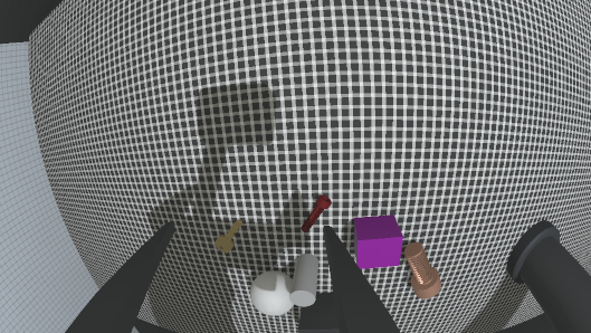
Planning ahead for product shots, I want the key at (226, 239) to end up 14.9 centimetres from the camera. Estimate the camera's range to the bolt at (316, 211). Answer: 20.1 centimetres
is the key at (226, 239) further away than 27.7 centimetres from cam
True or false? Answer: false
